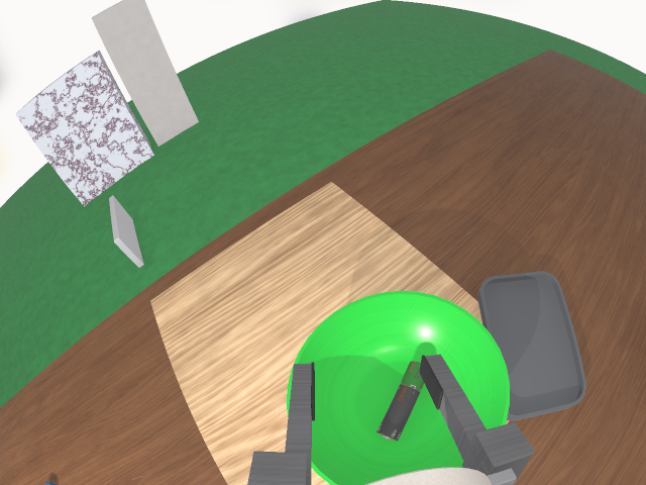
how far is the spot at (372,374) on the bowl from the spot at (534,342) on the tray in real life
6 inches
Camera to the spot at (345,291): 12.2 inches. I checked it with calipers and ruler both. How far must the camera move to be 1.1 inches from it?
11.1 inches
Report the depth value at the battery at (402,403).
8.3 inches
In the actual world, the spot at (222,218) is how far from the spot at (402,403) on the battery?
50.8 inches
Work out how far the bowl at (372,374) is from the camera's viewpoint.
9.8 inches
